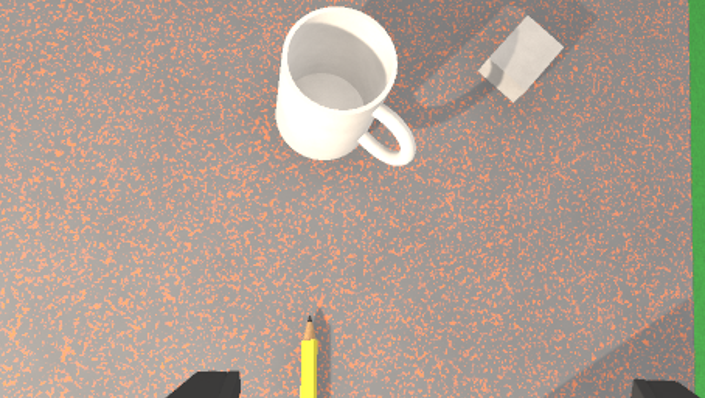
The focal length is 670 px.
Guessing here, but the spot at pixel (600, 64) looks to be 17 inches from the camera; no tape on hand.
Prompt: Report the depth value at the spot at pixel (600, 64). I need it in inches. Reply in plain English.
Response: I'd estimate 21.2 inches.

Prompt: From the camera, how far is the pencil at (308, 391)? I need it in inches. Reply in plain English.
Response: Roughly 17.5 inches from the viewpoint.

